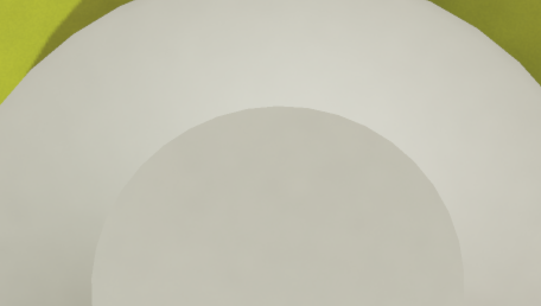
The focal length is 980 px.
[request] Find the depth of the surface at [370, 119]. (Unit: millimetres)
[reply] 272 millimeters
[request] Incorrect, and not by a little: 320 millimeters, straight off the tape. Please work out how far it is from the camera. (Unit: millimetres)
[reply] 320 millimeters
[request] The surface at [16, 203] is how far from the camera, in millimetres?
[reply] 305 millimeters
